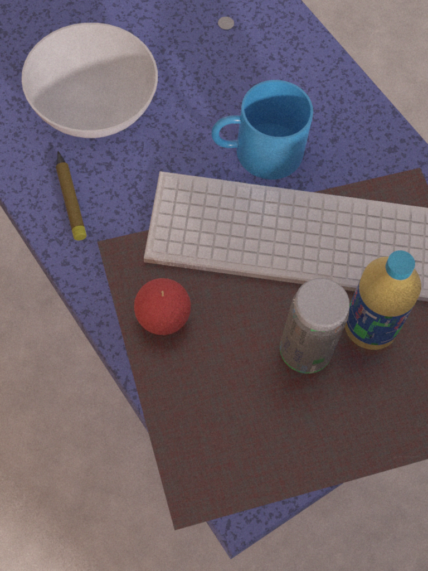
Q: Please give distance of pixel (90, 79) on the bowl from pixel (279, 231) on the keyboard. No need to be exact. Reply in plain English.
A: Taking depth into account, pixel (90, 79) on the bowl and pixel (279, 231) on the keyboard are 35cm apart.
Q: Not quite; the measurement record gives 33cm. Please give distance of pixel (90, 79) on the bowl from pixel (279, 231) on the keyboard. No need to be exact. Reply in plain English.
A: Pixel (90, 79) on the bowl and pixel (279, 231) on the keyboard are 33cm apart.
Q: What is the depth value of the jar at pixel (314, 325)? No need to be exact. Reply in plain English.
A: The z-distance from the camera to the jar at pixel (314, 325) is 99cm.
